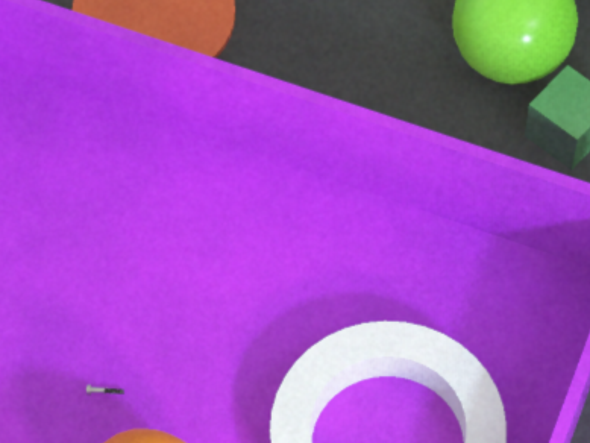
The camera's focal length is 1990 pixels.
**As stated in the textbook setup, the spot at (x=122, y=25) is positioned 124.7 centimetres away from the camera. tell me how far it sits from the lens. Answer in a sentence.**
It's 124.7 centimetres, as stated.

